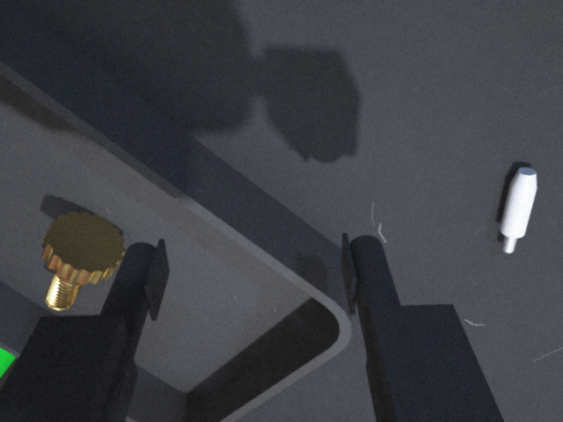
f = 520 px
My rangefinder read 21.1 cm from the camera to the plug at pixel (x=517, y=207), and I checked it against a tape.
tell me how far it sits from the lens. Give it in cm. 21.1 cm.
